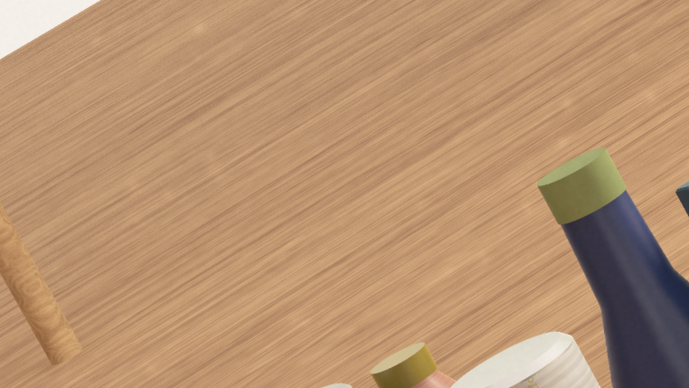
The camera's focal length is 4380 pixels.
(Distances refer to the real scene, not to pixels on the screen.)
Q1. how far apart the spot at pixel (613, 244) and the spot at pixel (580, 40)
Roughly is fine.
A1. Straight line: 2m.

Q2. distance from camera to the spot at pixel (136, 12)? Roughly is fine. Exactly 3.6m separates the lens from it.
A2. I'll go with the given 3.6m.

